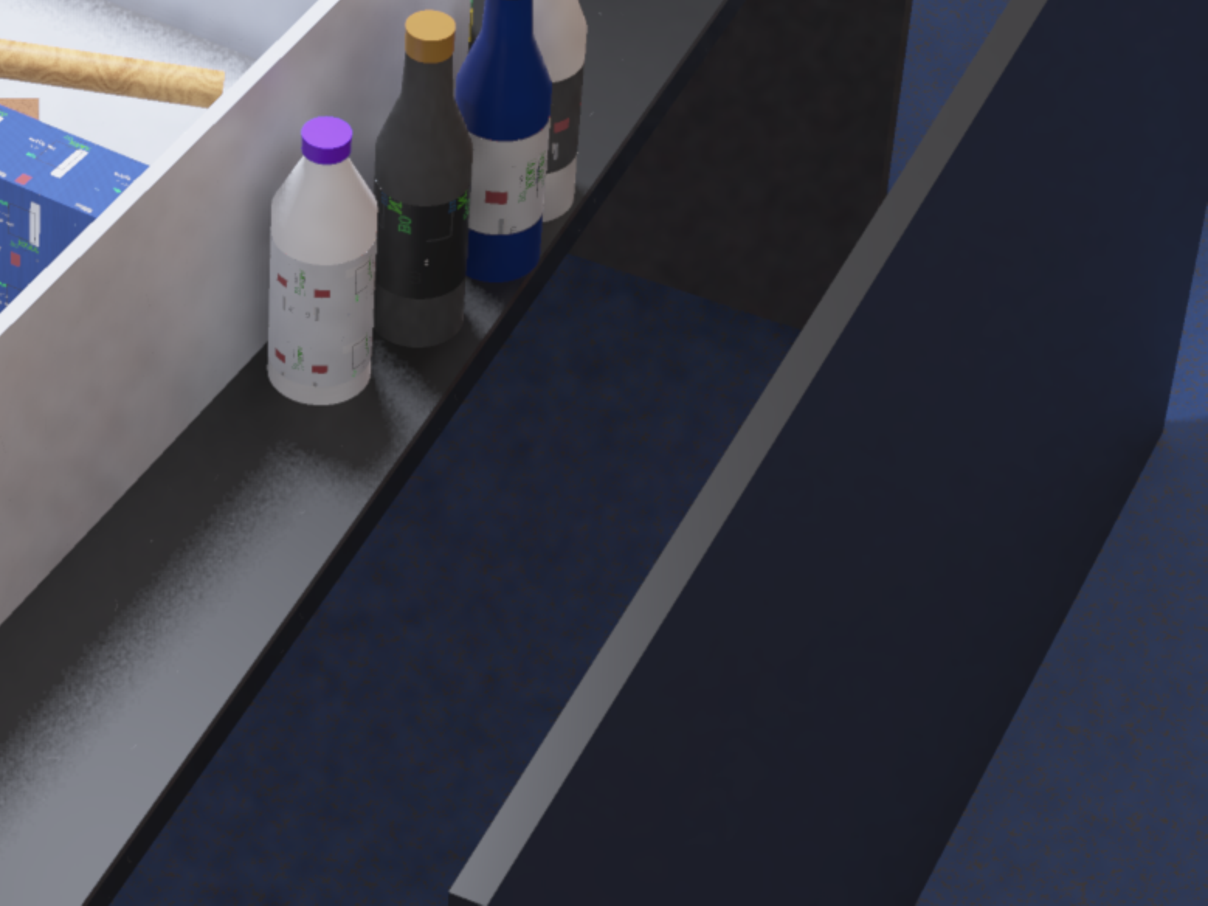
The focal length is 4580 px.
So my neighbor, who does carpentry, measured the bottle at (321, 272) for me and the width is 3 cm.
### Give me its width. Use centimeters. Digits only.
3

